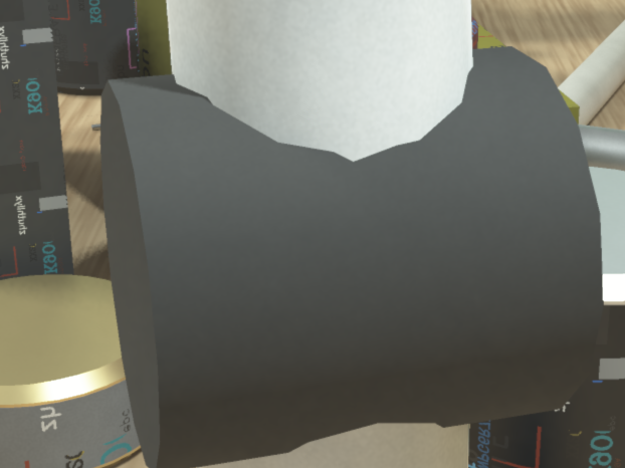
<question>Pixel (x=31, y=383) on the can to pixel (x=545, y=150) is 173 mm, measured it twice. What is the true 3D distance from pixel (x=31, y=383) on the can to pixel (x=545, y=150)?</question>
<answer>173 mm</answer>
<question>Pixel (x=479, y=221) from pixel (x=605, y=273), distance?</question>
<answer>Around 75 mm</answer>
